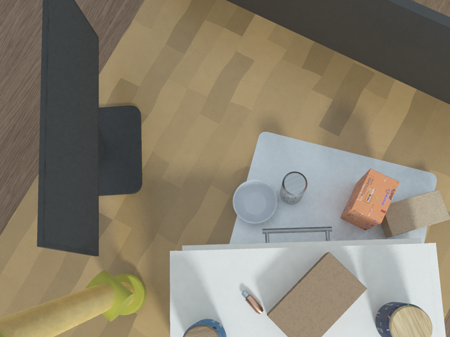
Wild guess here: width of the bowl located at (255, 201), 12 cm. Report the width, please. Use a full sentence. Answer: Measured across, the bowl located at (255, 201) comes to 10.2 cm.
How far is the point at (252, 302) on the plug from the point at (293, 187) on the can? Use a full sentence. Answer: The direct distance between the point at (252, 302) on the plug and the point at (293, 187) on the can works out to 25.3 cm.
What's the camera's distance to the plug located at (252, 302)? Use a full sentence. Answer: The plug located at (252, 302) sits 104.3 cm from the camera.
